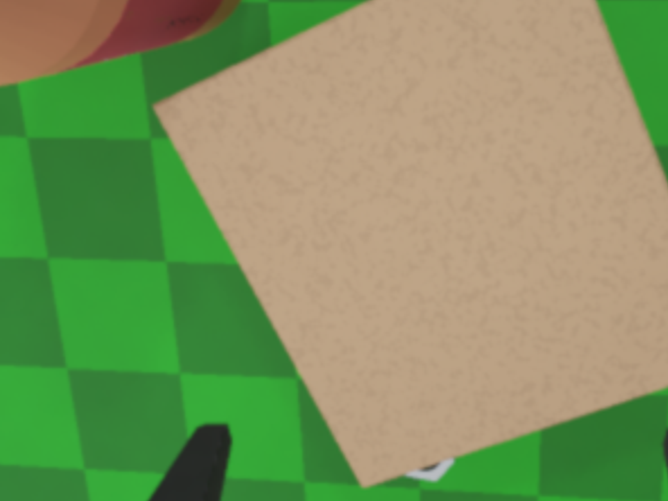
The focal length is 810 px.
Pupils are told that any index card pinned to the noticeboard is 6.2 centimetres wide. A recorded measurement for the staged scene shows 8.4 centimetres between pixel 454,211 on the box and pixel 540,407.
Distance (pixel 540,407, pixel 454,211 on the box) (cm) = 8.4
